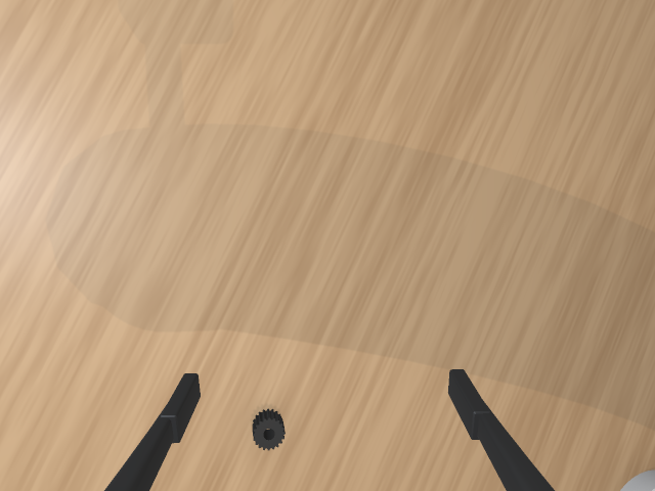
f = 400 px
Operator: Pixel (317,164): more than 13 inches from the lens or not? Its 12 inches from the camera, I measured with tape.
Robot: No.
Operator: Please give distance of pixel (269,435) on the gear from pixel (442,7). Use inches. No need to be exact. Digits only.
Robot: 14
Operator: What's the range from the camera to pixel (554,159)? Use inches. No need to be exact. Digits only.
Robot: 14
